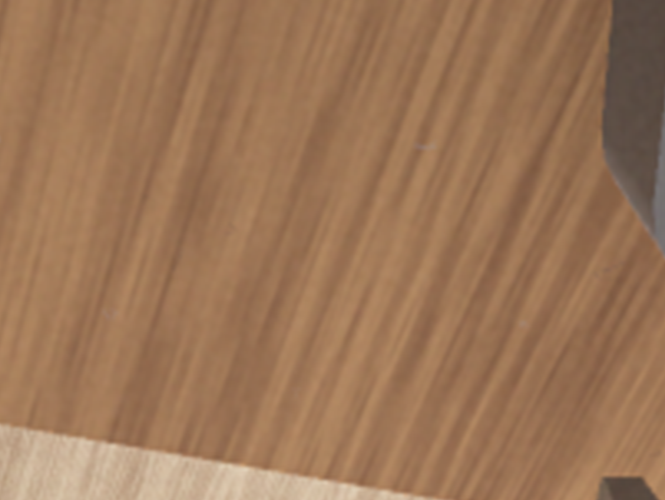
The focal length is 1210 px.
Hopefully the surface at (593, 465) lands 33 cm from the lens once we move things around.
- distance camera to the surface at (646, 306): 26.4 cm.
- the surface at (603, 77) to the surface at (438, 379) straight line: 7.6 cm.
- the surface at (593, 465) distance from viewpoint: 28.8 cm.
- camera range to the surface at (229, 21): 21.6 cm.
